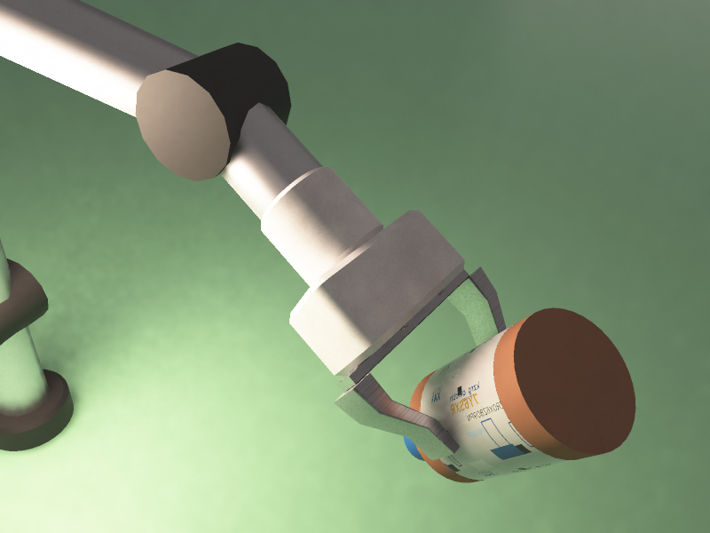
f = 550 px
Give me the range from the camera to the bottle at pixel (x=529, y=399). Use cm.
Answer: 22.9
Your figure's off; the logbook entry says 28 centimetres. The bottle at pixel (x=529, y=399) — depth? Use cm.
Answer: 28
